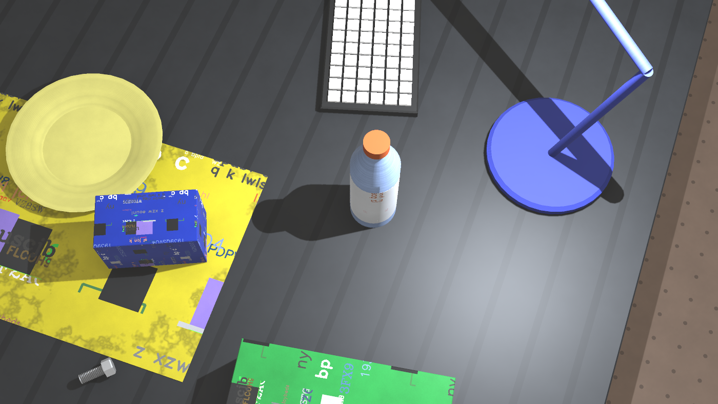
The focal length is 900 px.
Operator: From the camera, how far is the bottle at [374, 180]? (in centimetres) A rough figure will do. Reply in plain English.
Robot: Looks like 102 cm.
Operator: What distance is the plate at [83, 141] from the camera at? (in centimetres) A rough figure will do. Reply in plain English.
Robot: Roughly 119 cm from the viewpoint.
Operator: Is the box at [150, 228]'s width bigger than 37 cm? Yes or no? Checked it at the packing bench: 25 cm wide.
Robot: no
